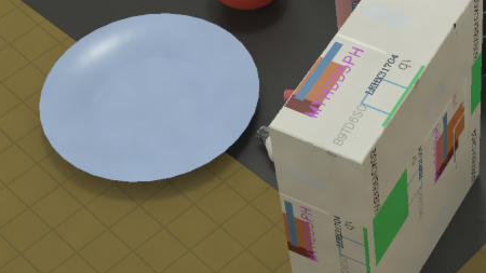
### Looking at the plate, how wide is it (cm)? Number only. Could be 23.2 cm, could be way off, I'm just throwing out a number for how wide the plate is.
16.8

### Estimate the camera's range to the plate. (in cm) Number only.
114.3

